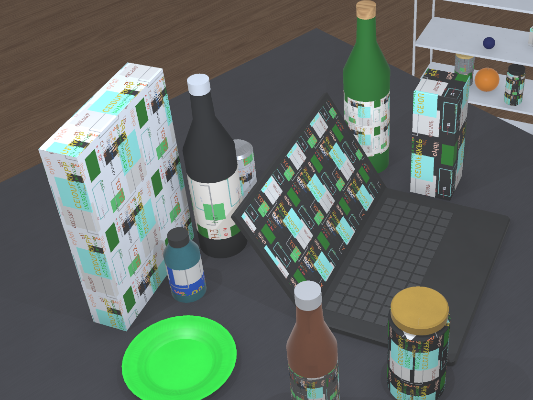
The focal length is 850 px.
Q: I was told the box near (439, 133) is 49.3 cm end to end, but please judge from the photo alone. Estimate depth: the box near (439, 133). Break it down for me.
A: Actual size: about 21.0 cm
Opposite edges: (432, 196), (443, 71)
Size in the image = sqrt((443 - 432)^2 + (196 - 71)^2) = 125 px
Distance from the camera = focal length * actual size / size in the image = 850 * 21.0 / 125 = 142.8 cm
